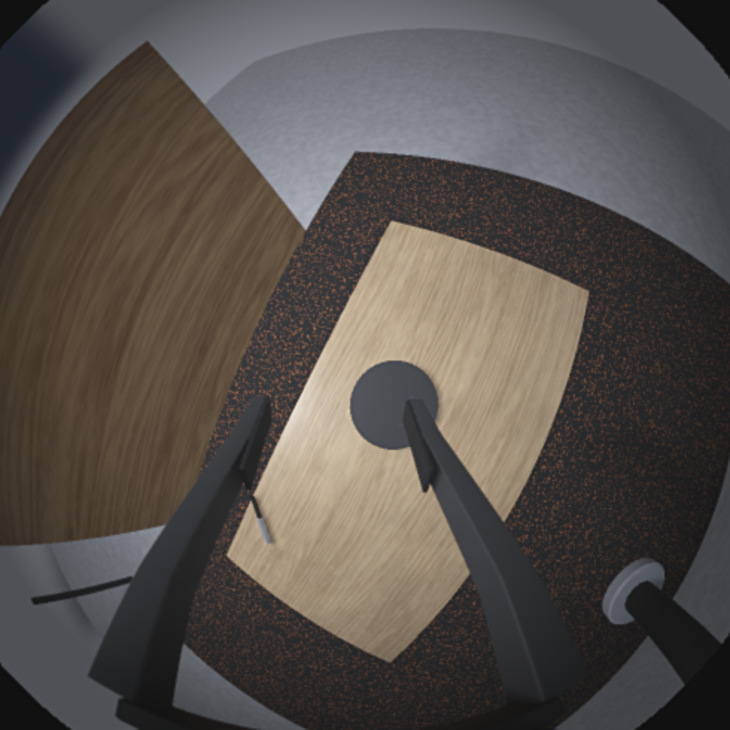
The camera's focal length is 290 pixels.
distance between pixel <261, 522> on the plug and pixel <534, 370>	14.3 inches
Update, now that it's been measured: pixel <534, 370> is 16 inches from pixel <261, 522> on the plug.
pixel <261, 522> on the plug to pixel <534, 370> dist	16 inches
